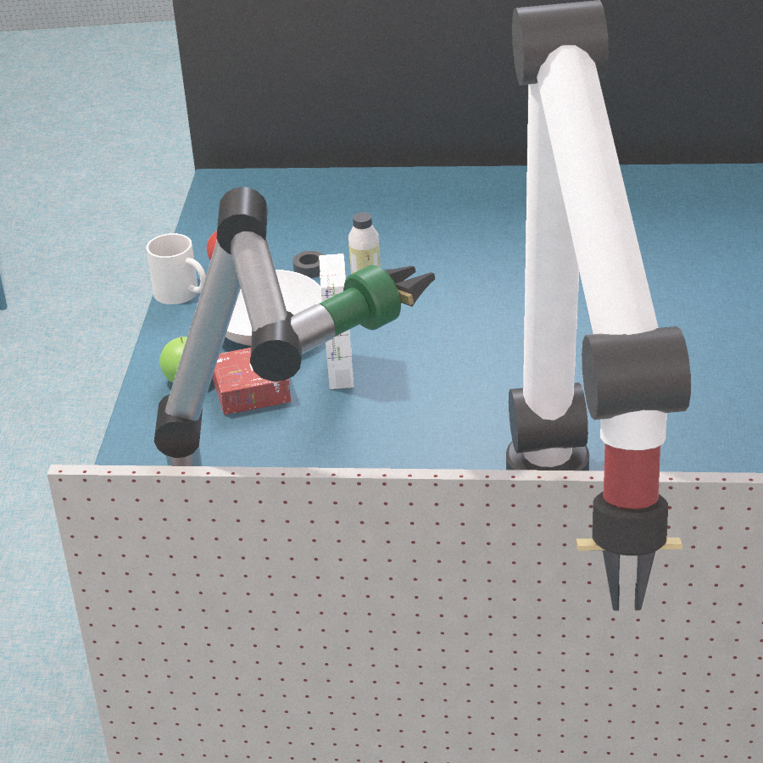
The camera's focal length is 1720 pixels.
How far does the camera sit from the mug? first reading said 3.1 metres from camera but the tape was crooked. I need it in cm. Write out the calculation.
Actual size: about 8.2 cm
Opposite edges: (150, 272), (199, 264)
Apparent size = sqrt((199 - 150)^2 + (272 - 264)^2) = 50 px
Distance = focal length * actual size / apparent size = 1720 * 8.2 / 50 = 282.1 cm
